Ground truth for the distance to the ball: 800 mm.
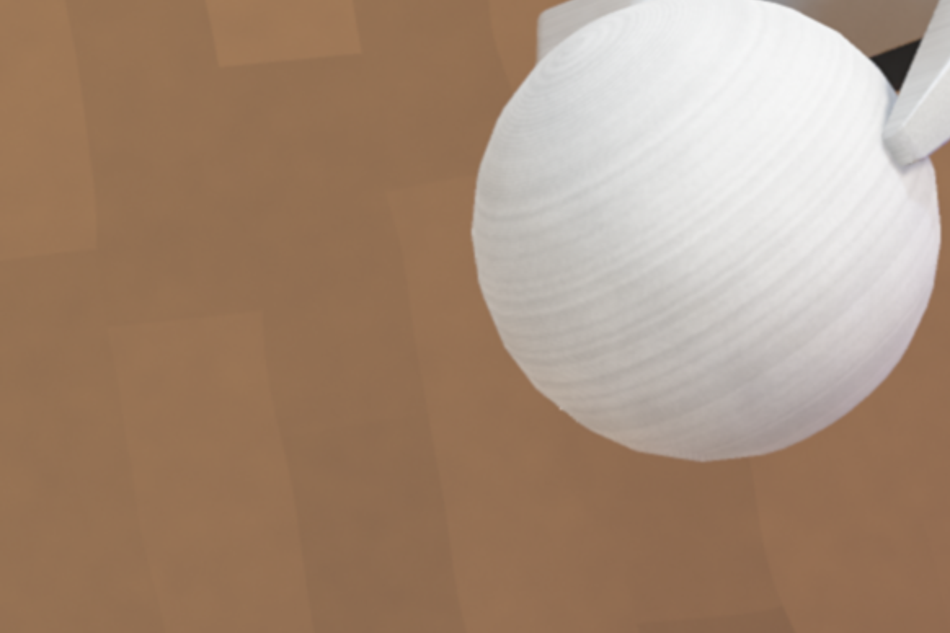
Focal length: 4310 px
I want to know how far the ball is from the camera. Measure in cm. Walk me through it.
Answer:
Depth = 80.0 cm (as stated)
Answer: 80.0 cm
